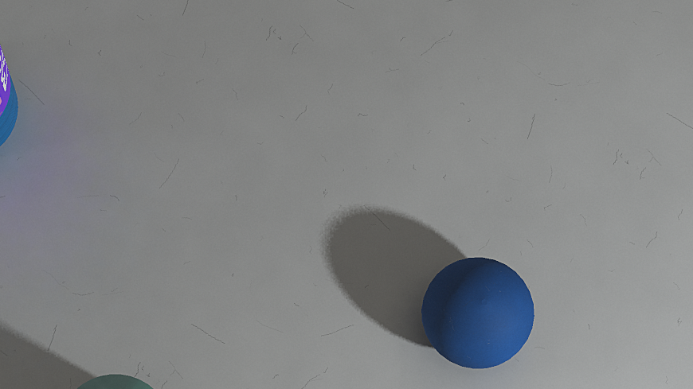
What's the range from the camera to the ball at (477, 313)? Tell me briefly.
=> The camera is separated from the ball at (477, 313) by 101.4 centimeters.
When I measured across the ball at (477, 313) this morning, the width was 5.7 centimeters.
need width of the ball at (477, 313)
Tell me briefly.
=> Width-wise, the ball at (477, 313) comes in at 5.7 centimeters.
